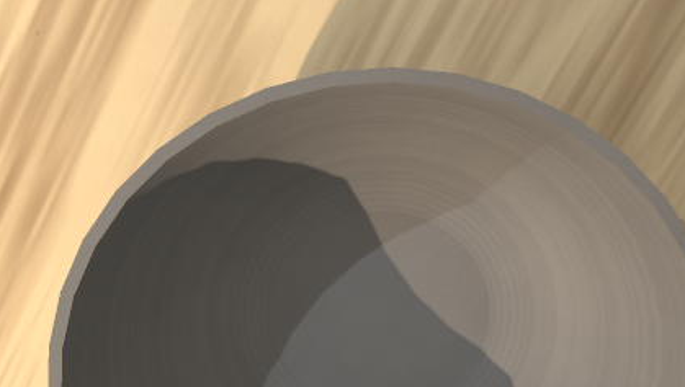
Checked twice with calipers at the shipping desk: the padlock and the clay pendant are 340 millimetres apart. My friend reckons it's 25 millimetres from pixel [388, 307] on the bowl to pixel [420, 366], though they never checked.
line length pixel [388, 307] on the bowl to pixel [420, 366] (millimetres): 20
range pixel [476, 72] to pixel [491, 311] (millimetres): 66
